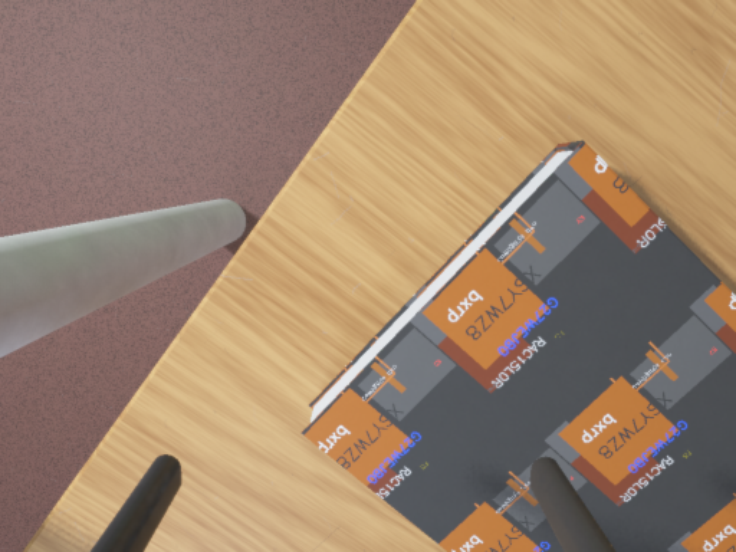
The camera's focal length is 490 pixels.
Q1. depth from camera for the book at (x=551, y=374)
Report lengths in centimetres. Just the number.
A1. 18.4

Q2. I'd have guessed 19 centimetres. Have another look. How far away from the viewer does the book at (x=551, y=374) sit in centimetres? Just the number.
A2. 18.4

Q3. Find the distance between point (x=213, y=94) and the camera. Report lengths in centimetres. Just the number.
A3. 95.8

